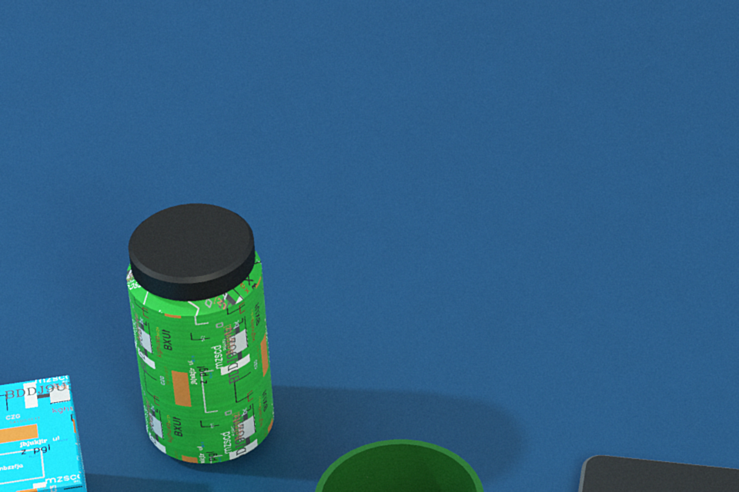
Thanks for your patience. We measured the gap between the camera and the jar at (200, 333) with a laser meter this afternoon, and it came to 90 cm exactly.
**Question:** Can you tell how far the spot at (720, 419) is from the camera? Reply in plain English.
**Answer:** 96.4 cm from the camera.

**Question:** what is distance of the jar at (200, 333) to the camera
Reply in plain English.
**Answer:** The answer is 90 cm.

